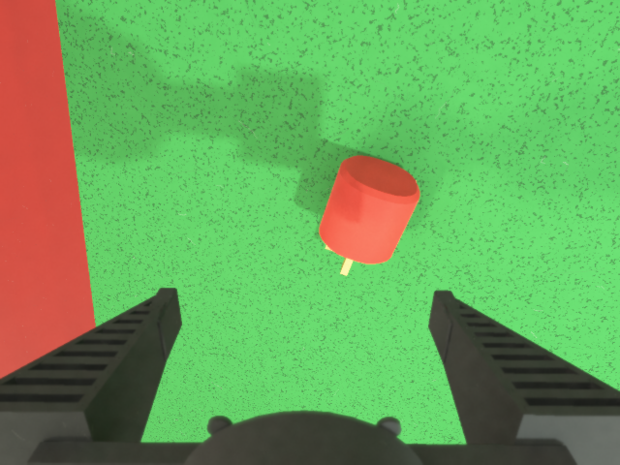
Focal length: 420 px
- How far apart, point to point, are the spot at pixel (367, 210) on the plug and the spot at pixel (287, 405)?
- 24 cm.
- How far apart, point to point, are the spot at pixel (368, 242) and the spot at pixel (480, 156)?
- 8 cm.
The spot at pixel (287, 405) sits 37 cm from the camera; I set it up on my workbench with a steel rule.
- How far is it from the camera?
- 37 cm.
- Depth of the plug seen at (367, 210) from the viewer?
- 21 cm.
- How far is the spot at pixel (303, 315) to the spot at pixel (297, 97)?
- 16 cm.
